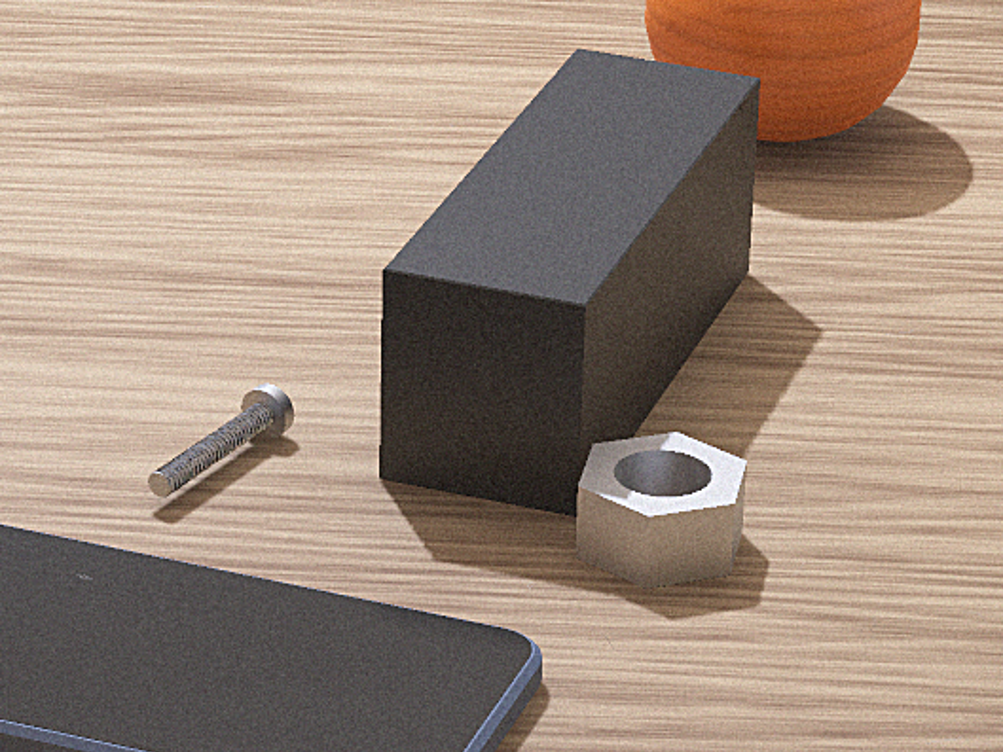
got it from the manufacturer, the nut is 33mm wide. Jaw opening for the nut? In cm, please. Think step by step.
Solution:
Real size: about 3.3 cm (as stated)
No estimate is needed, so the answer is 3.3 cm.
